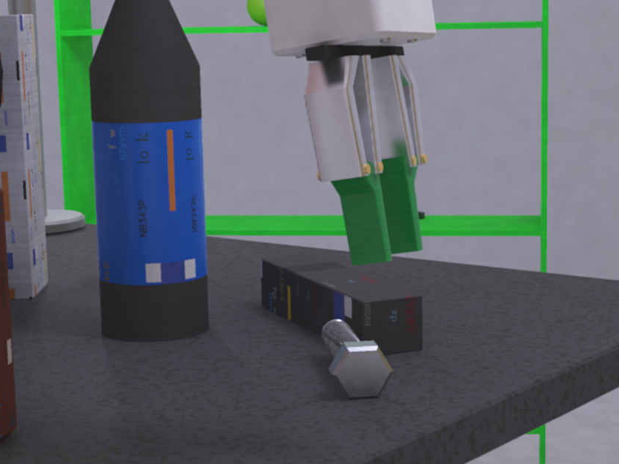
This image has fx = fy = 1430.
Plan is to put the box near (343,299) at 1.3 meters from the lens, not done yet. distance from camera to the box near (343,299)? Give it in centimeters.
94.2
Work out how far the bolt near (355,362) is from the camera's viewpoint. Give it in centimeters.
81.7
